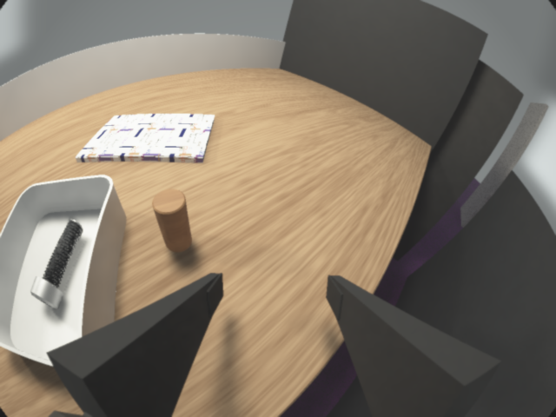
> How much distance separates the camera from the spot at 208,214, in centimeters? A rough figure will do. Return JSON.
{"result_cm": 22}
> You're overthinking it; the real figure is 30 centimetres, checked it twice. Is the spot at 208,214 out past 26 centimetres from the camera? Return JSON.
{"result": true}
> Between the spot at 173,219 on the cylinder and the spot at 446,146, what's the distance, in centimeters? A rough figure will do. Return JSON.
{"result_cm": 132}
